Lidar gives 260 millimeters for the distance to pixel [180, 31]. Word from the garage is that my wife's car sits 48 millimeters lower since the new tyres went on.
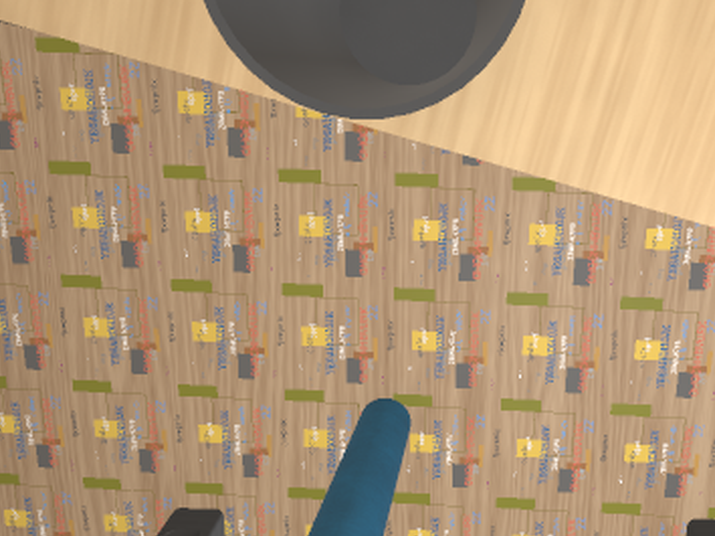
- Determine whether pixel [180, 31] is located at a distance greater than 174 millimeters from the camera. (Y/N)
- Y
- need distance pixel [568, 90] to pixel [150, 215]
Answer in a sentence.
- The straight-line distance between pixel [568, 90] and pixel [150, 215] is 858 millimeters.
